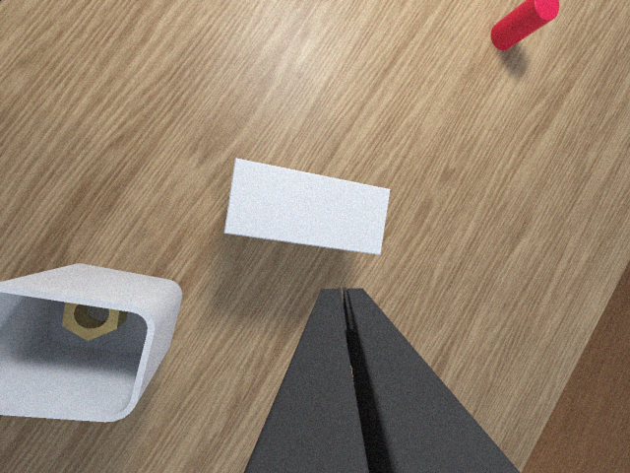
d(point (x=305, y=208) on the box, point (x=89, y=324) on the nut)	20.3 cm
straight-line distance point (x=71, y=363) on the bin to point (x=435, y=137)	39.8 cm
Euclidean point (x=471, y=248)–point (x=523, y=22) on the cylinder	24.3 cm
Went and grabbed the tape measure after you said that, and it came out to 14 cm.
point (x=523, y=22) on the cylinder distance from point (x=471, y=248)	14 cm
